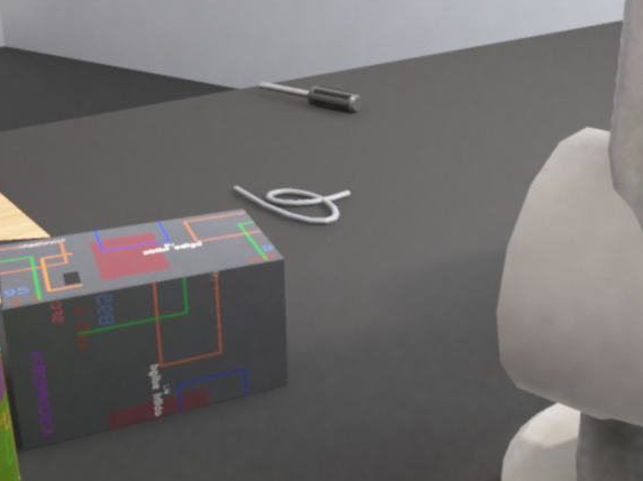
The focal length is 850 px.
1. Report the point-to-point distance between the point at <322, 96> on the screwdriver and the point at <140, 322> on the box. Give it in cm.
about 56.4 cm
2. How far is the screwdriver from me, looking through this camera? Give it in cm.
about 92.6 cm
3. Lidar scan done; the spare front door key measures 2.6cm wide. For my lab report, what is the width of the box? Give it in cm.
about 12.1 cm
